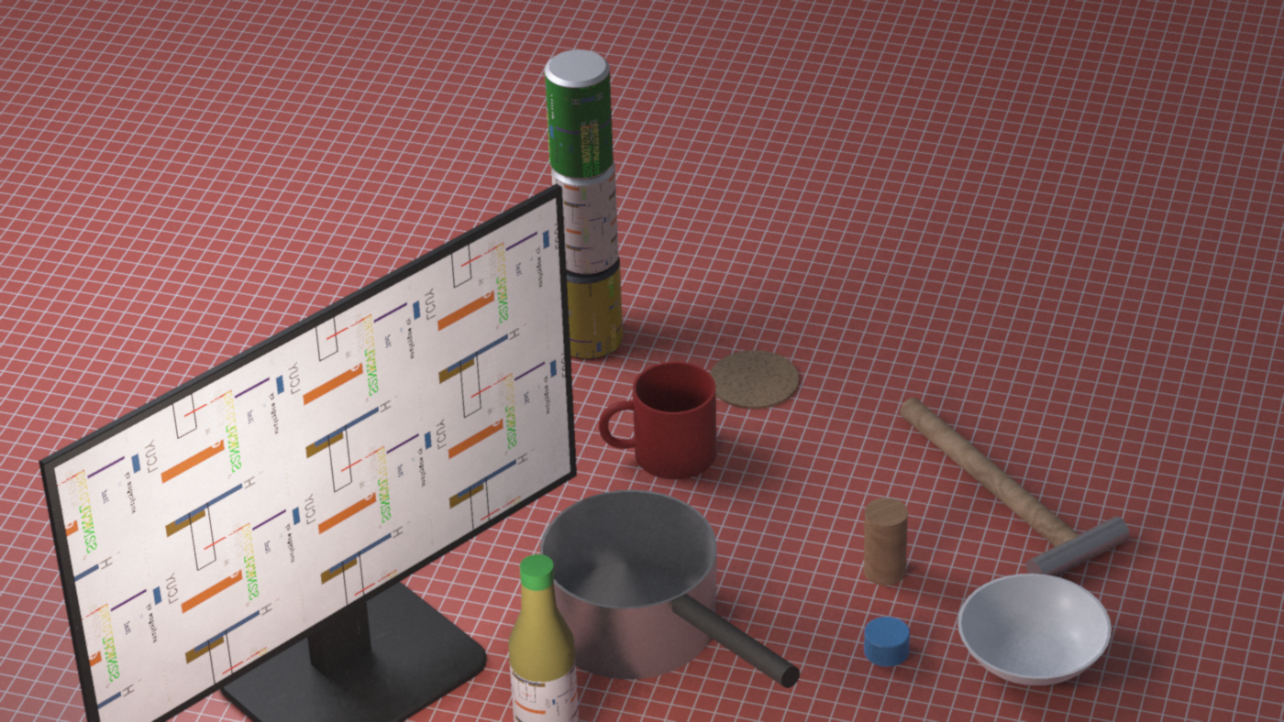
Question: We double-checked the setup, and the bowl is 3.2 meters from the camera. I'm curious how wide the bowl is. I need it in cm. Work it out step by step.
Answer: Depth ~ 320.0 cm (from the question)
Opposite edges: (958, 629), (1110, 629)
Size in the image = 1110 - 958 = 152 px
Focal length ~ 3310 px
Physical size = depth * size in the image / focal length = 320.0 * 152 / 3310 = 14.7 cm
